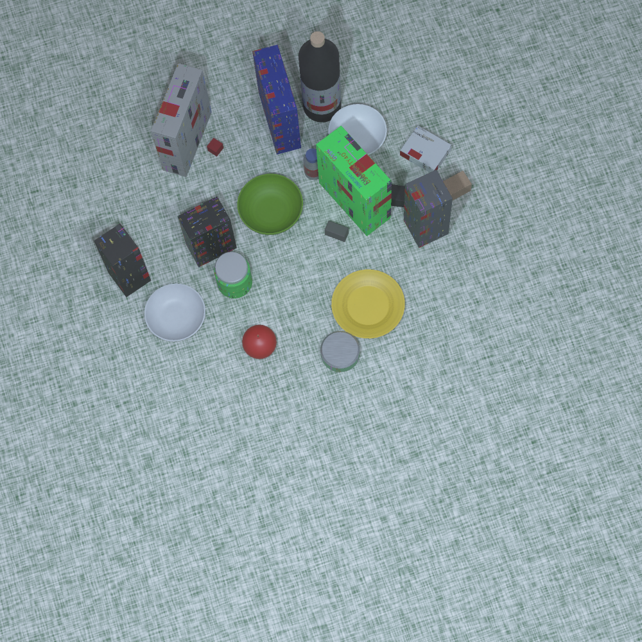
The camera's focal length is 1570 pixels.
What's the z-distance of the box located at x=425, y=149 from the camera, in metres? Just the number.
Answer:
3.52
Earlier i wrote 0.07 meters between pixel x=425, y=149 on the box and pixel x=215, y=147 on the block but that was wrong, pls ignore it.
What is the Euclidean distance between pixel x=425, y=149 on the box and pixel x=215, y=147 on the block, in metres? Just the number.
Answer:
0.47
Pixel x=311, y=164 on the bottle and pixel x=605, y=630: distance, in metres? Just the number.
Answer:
1.18
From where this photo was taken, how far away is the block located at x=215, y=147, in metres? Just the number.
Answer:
3.55
